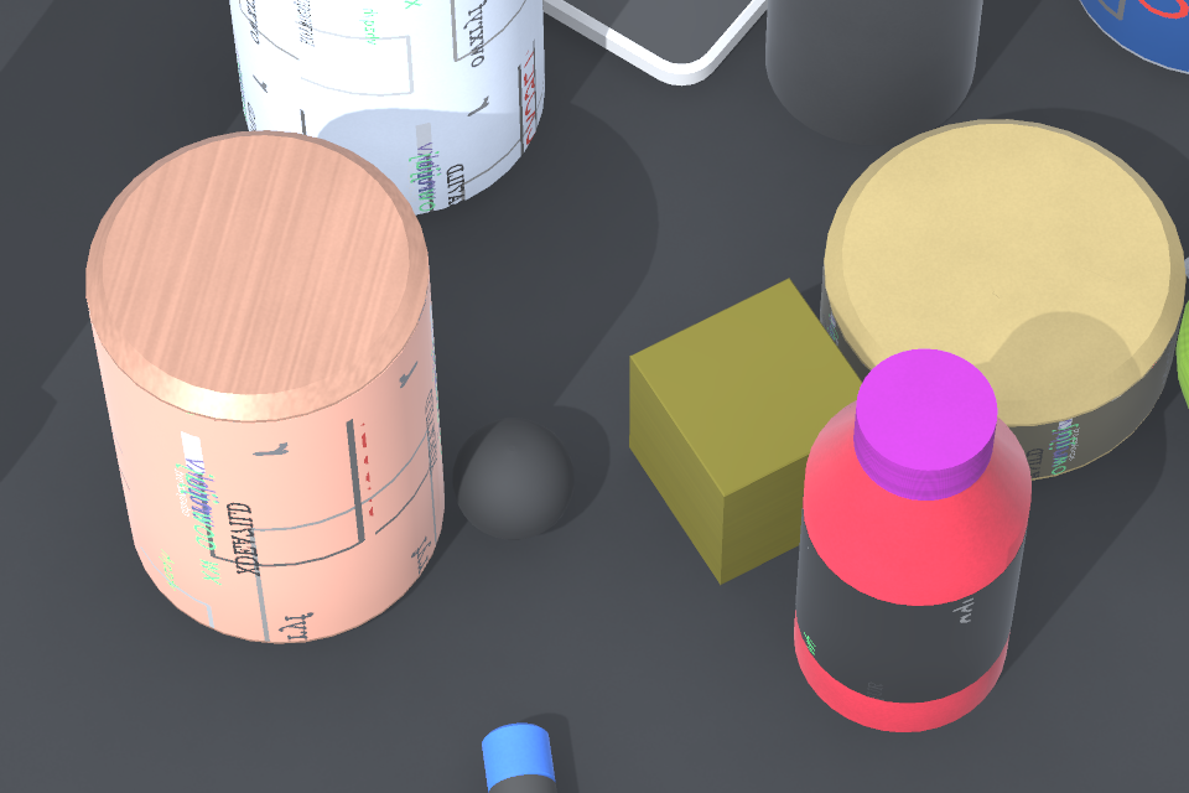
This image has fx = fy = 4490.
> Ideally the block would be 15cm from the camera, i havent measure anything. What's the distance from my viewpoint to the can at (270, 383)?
95cm
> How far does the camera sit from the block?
102.2cm
